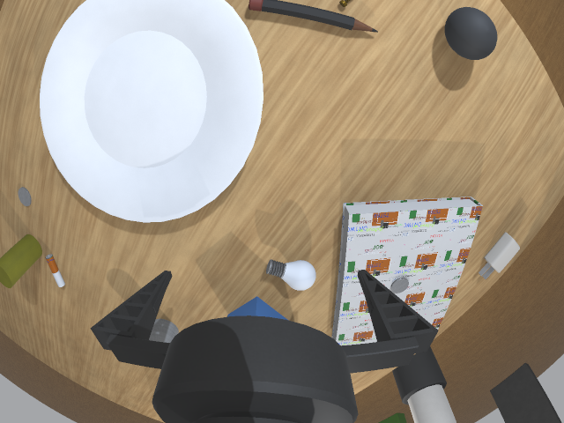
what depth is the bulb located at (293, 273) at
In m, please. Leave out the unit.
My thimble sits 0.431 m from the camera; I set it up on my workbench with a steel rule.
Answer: 0.233
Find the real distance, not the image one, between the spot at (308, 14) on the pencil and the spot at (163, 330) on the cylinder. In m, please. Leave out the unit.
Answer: 0.333
